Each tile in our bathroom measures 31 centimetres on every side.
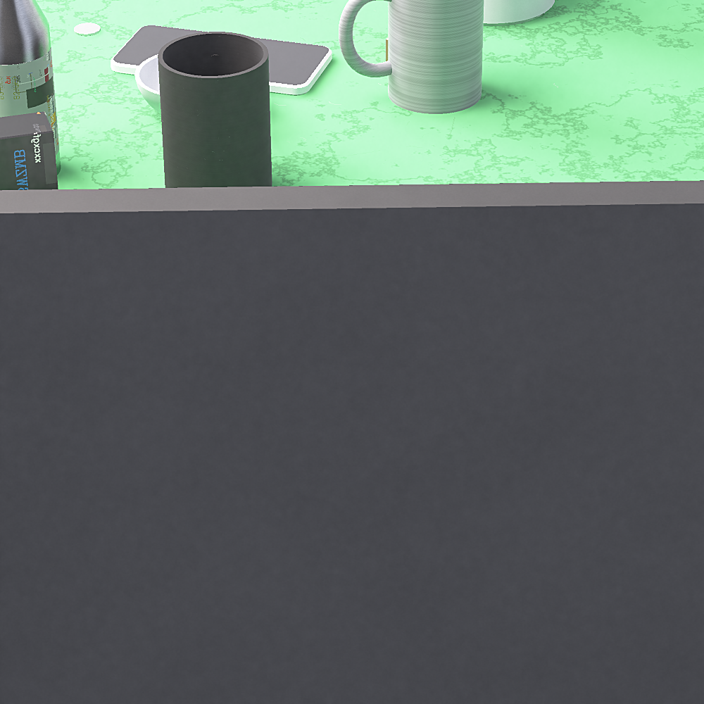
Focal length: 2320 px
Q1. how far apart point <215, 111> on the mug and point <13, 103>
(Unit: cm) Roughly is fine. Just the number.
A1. 14

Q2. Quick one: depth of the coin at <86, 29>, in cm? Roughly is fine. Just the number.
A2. 175

